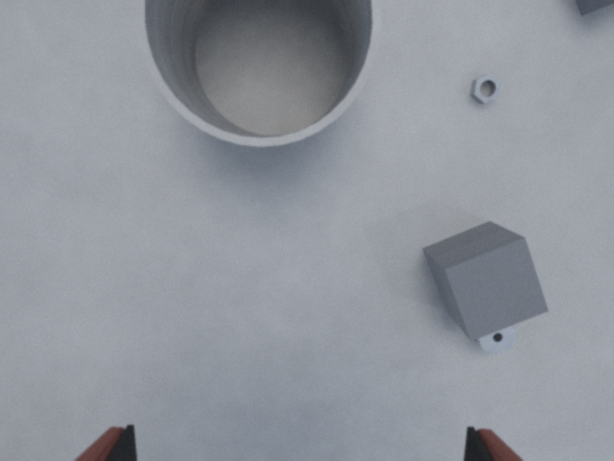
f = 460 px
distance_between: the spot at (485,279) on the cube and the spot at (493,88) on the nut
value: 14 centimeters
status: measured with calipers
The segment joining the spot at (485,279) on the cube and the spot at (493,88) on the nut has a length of 14 centimeters.
